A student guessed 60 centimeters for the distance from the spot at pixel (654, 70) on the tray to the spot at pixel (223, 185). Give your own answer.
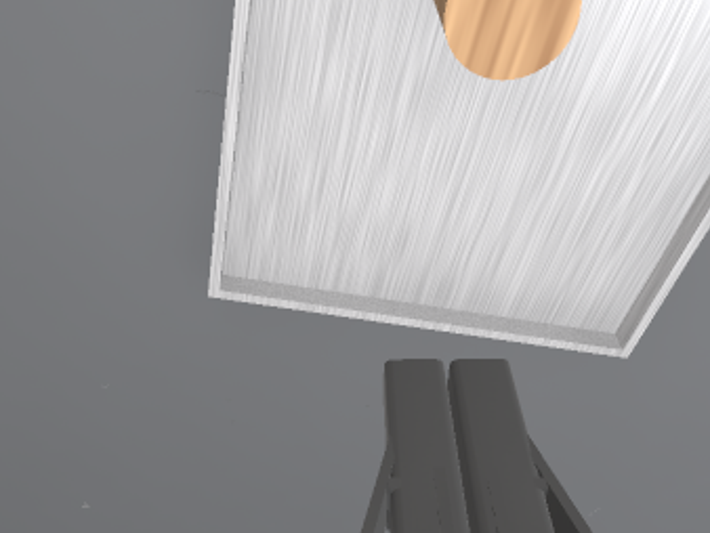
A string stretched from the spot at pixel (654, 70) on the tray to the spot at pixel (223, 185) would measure 16 centimeters.
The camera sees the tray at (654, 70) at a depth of 24 centimeters.
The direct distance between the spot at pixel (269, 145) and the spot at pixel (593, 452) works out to 25 centimeters.
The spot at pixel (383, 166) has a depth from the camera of 26 centimeters.
